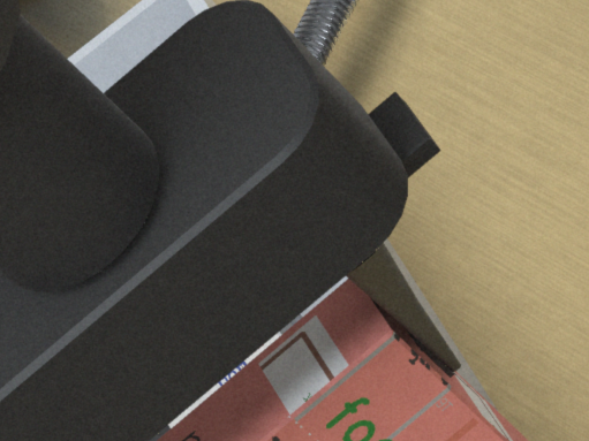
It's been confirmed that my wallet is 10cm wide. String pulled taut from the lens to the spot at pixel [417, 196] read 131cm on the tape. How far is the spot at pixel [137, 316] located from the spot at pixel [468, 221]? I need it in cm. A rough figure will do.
Straight line: 50cm.
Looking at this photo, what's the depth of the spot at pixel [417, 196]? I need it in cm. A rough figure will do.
It's 131cm away.
